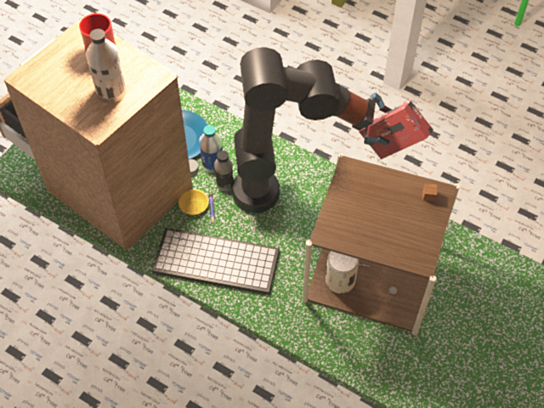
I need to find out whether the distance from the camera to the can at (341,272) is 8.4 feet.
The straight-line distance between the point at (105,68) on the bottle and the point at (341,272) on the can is 2.3 feet.
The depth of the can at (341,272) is 6.6 feet.
